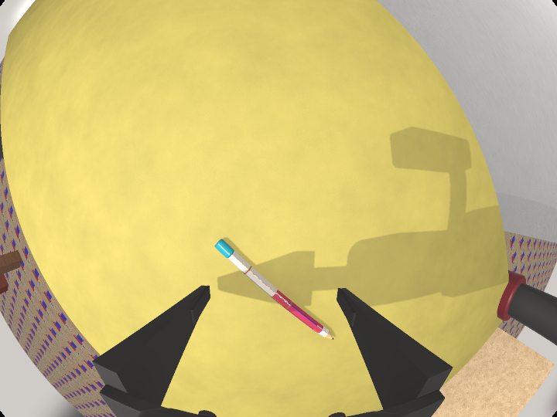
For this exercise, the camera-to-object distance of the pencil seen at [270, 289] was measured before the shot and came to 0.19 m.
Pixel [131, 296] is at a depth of 0.192 m.
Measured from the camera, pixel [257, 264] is 0.197 m away.
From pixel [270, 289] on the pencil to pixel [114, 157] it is 0.211 m.
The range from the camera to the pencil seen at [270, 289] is 0.19 m.
